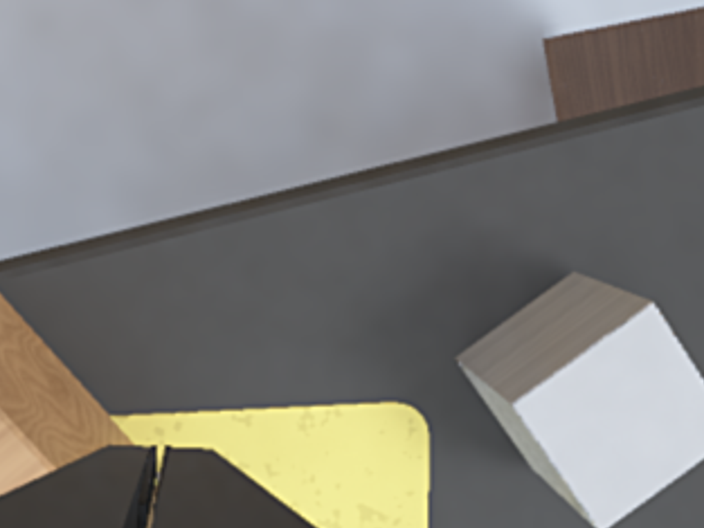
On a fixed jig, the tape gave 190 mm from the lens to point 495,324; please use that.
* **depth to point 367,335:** 185 mm
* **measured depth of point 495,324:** 190 mm
